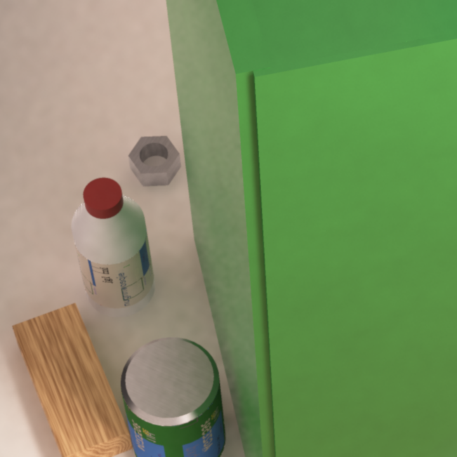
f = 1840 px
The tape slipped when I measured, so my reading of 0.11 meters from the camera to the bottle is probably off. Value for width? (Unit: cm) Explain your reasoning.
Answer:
Distance from the camera ≈ 145.7 cm
Edge pixels: (77, 254), (148, 240)
Span in the image = √((148 - 77)² + (254 - 240)²) = 72 px
Physical span = distance from the camera · span in the image / focal length = 145.7 · 72 / 1840 = 5.7 cm
